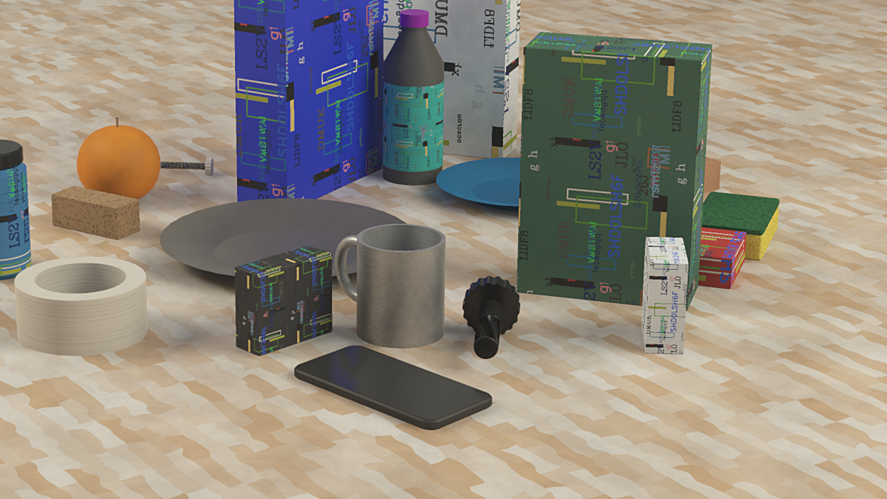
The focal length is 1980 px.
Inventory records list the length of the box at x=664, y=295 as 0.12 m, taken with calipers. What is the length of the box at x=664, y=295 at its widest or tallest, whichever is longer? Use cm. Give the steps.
True size ≈ 12.0 cm (from the question)
So the length is 12.0 cm.
